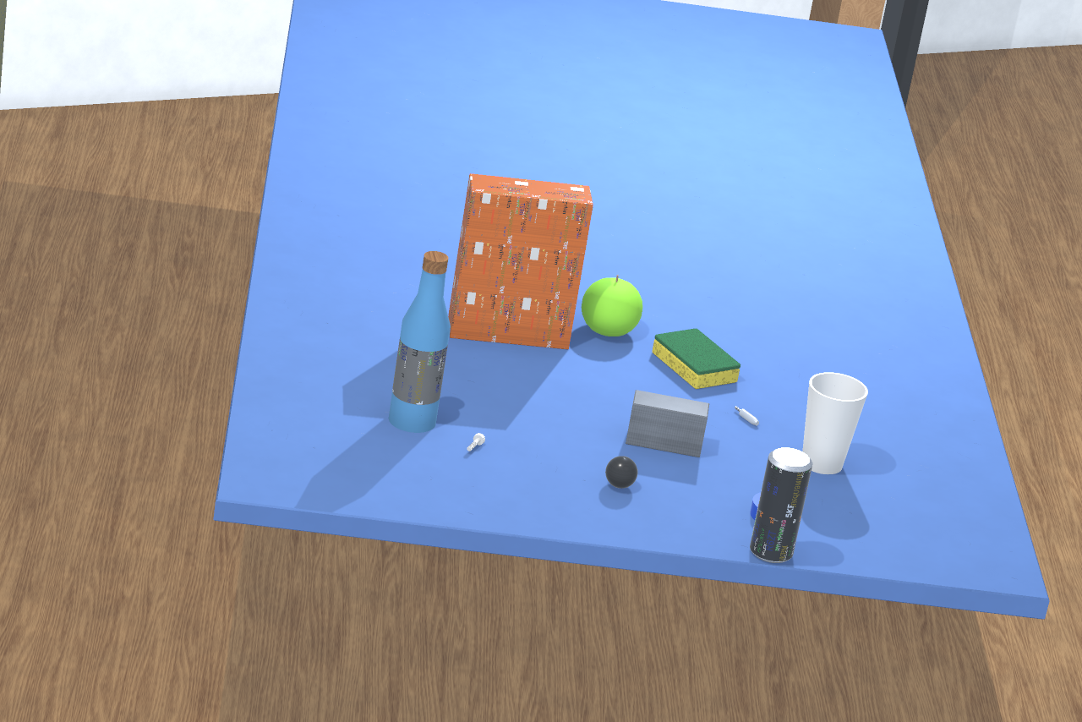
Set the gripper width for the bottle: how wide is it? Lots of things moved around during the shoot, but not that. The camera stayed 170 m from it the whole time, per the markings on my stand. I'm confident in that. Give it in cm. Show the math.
170 m can't be right, so I'll go by the picture.
Depth ≈ 386.8 cm
Endpoints: (400, 338), (447, 345)
Apparent span = √((447 - 400)² + (345 - 338)²) = 48 px
Focal length ≈ 3140 px
True span = depth × apparent span / focal length = 386.8 × 48 / 3140 = 5.9 cm
